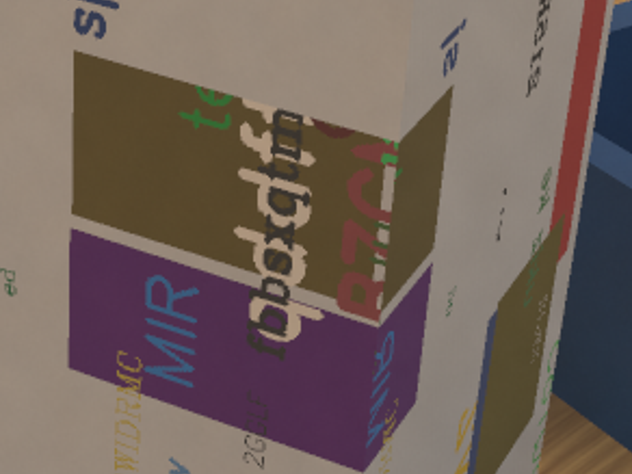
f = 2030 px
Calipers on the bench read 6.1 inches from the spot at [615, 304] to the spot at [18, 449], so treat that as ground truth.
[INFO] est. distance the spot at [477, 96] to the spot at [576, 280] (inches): 6.4
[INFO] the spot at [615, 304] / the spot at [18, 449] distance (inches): 6.1
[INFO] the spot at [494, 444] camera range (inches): 9.1
